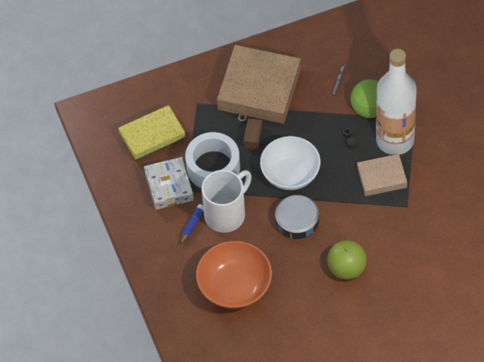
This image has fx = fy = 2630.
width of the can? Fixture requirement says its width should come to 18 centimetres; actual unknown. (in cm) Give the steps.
Distance ≈ 509.6 cm
Endpoints: (275, 217), (319, 217)
Apparent size = 319 − 275 = 44 px
True size = distance × apparent size / focal length = 509.6 × 44 / 2630 = 8.5 cm
